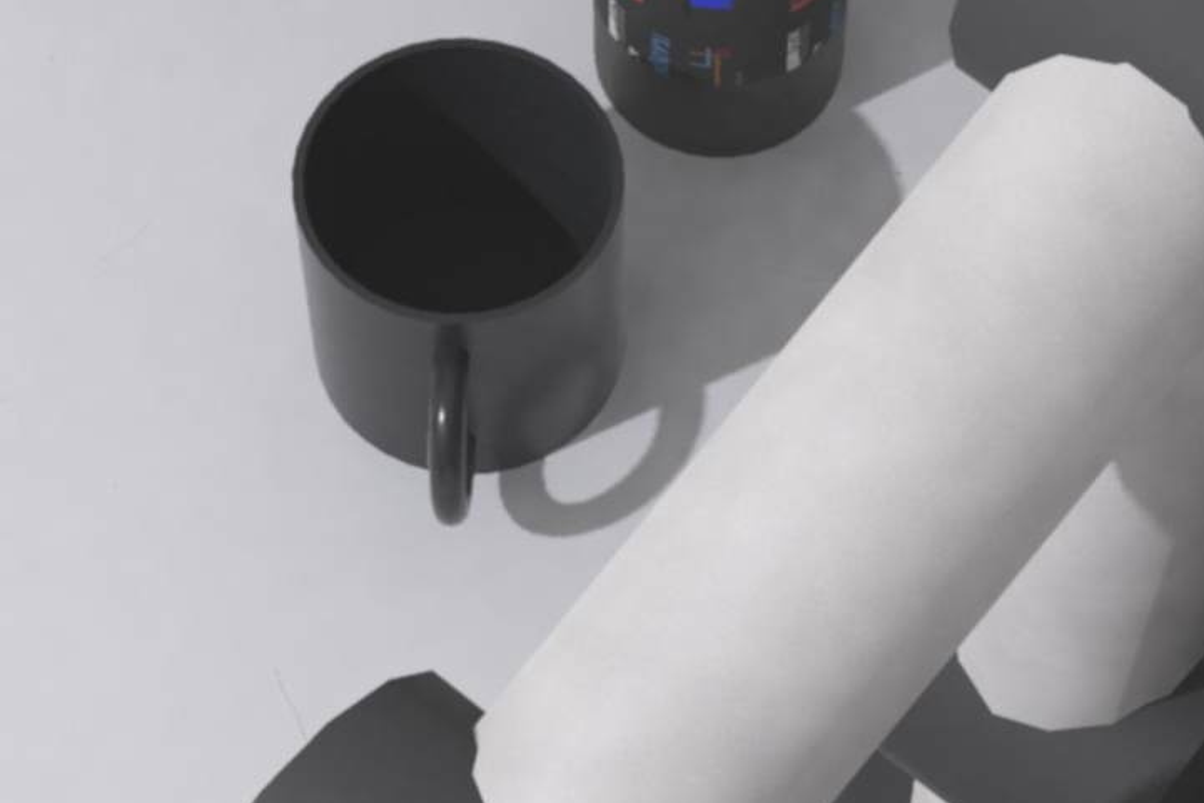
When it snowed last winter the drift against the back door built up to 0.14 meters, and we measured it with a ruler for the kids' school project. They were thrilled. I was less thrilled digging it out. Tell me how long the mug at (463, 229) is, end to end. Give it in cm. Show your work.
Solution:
Distance ≈ 122.8 cm
Edge pixels: (437, 39), (499, 472)
Size in the image = √((499 - 437)² + (472 - 39)²) = 437 px
Focal length ≈ 4330 px
Real size = distance · size in the image / focal length = 122.8 · 437 / 4330 = 12.4 cm
